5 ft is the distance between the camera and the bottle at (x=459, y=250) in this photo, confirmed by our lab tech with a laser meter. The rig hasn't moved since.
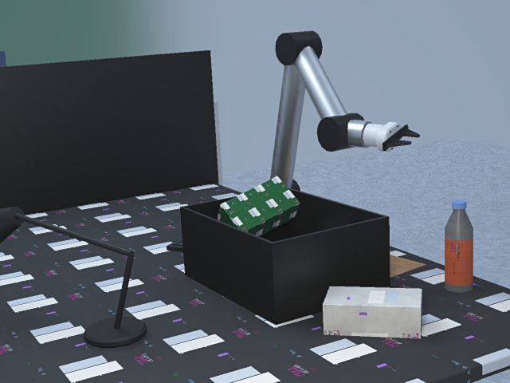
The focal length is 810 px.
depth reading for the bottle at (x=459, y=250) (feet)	5
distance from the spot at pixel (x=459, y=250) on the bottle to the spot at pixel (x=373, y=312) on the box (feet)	1
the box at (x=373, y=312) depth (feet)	4
